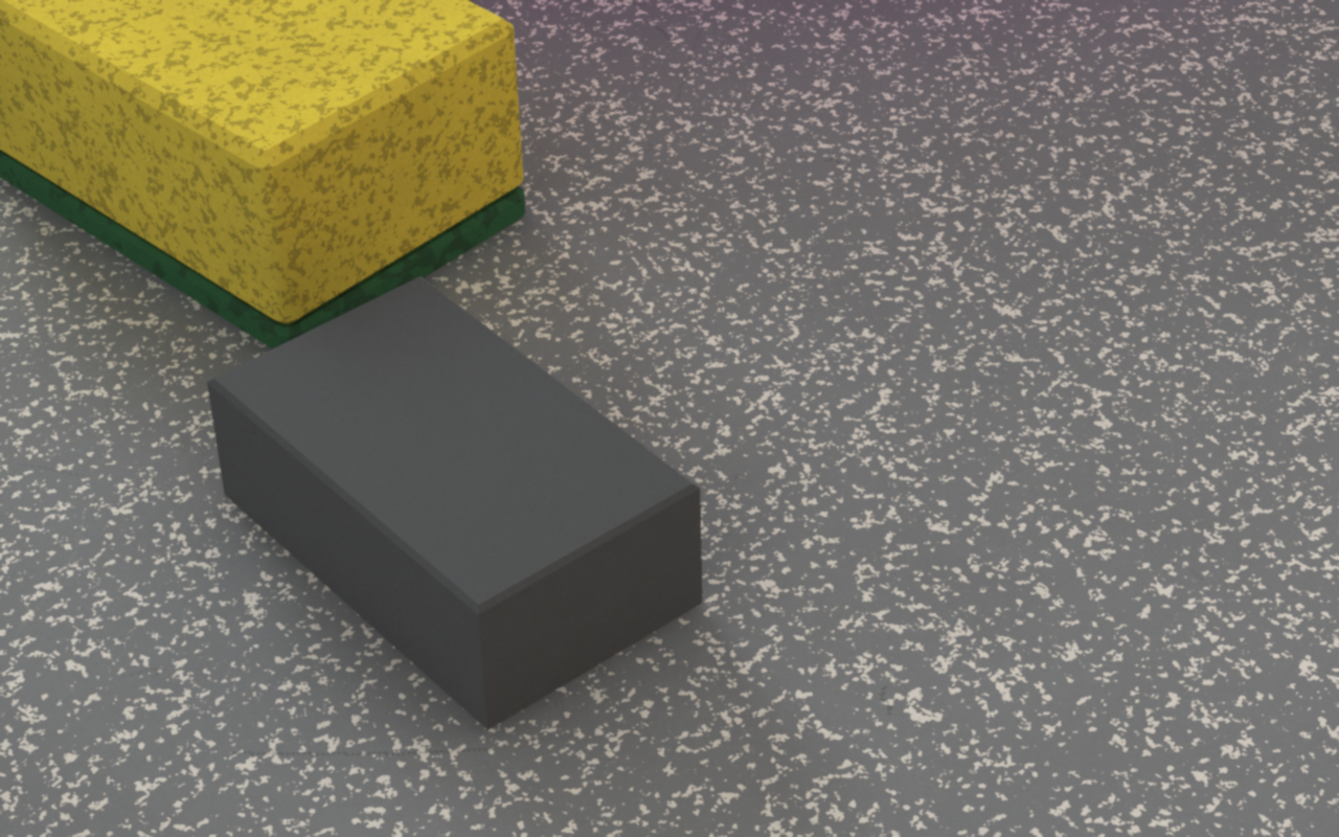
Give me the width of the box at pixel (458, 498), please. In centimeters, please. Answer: roughly 4.5 cm
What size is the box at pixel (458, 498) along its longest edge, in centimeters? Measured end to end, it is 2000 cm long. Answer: 2000 cm can't be right. It looks like about 7.1 cm.
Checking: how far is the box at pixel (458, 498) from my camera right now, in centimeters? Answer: roughly 41.8 cm
